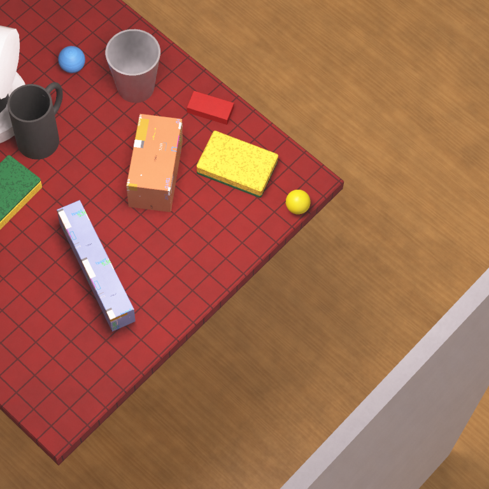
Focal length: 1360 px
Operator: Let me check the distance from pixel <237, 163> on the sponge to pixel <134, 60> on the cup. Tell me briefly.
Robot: Estimated: 24 cm.
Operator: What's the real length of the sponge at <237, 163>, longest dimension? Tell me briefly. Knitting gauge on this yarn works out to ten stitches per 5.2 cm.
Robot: Around 11 cm, longest side.
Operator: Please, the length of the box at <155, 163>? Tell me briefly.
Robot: I'd say 14 cm.
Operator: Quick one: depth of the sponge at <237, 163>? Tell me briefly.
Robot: That's 209 cm.
